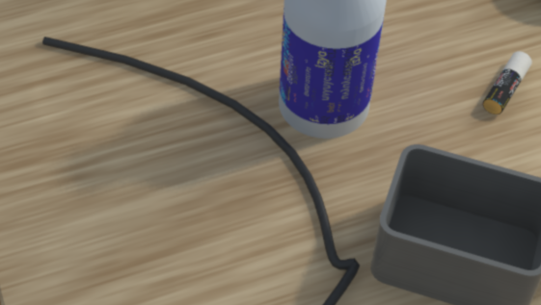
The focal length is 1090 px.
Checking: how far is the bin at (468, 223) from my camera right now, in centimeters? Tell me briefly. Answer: That's 67.3 centimetres.
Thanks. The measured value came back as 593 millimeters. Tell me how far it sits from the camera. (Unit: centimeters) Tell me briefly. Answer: 59.3 centimetres.
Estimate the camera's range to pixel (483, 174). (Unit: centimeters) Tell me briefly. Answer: The depth is 56.8 centimetres.
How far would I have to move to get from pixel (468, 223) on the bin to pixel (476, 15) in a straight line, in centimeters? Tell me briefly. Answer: I get 16.1 centimetres.
